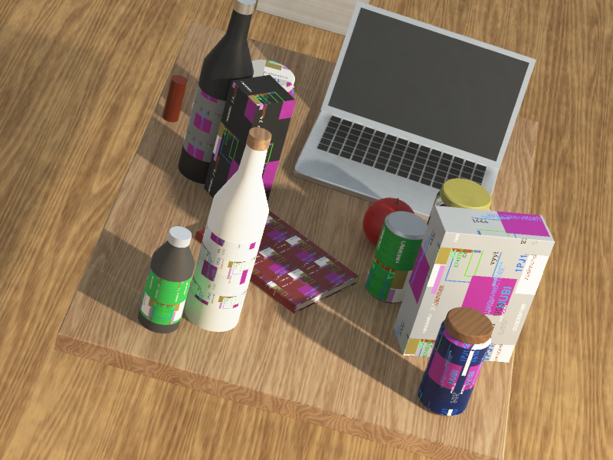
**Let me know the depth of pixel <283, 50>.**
About 11.3 feet.

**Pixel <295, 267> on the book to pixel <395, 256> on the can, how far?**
That's roughly 0.5 feet.

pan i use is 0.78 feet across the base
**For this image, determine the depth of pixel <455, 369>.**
8.8 feet.

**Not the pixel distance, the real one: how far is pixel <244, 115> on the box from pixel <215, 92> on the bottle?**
Straight line: 0.2 feet.

